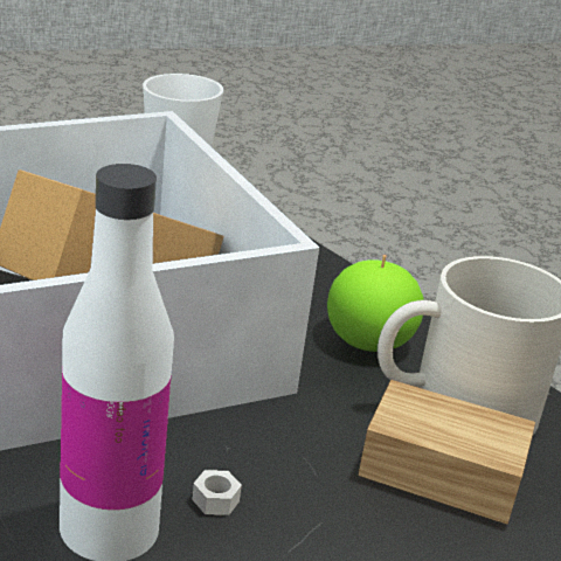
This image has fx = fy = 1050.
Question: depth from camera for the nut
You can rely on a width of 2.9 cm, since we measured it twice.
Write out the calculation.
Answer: Real span = 2.9 cm (your figure)
Endpoints: (193, 490), (239, 494)
Apparent span = √((239 − 193)² + (494 − 490)²) = 46 px
Distance = focal length × real span / apparent span = 1050 × 2.9 / 46 = 66.2 cm
